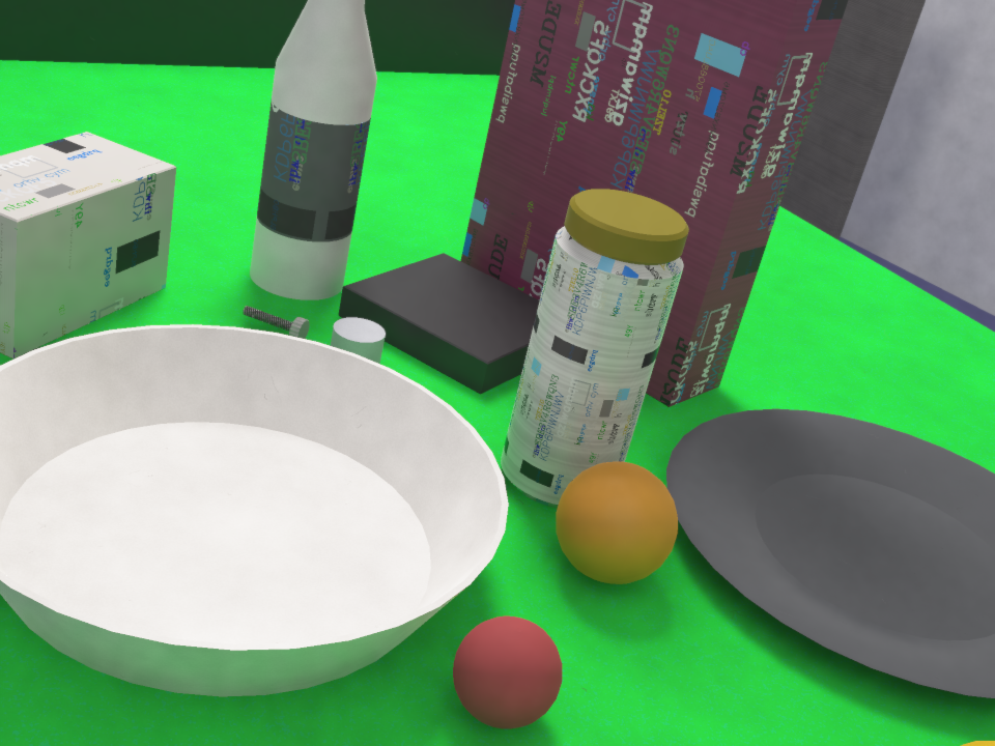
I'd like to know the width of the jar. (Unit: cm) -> 6 centimeters
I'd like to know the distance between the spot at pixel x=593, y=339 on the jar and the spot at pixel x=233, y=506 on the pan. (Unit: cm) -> It's about 18.3 centimeters.
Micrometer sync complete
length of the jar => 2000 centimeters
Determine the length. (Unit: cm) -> 2000 centimeters can't be right. It looks like about 15.9 centimeters.
